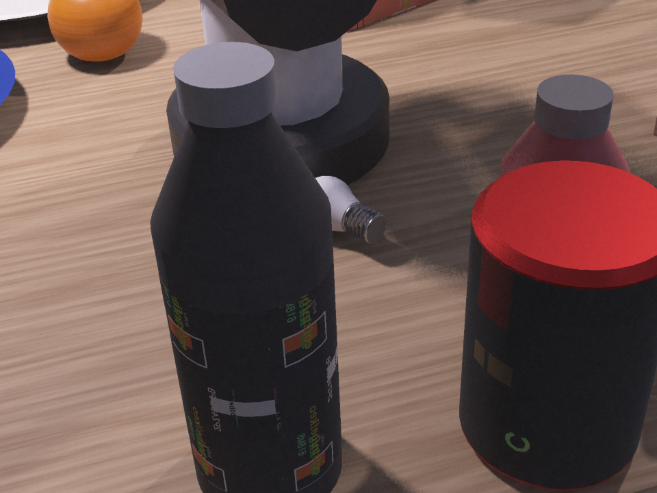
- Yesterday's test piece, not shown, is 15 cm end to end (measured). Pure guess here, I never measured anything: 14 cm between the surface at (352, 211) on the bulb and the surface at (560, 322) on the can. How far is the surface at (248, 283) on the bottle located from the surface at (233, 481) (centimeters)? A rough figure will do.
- ~10 cm
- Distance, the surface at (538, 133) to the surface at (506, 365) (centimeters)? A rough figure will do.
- ~10 cm
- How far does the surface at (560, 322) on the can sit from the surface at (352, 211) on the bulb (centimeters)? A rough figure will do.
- ~19 cm
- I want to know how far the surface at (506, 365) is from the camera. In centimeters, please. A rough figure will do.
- ~35 cm
